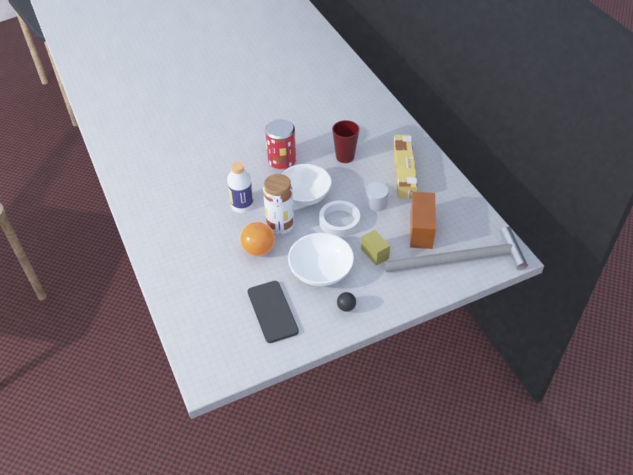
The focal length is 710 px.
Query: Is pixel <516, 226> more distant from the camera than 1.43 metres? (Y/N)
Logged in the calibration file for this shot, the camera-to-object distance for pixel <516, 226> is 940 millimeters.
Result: N
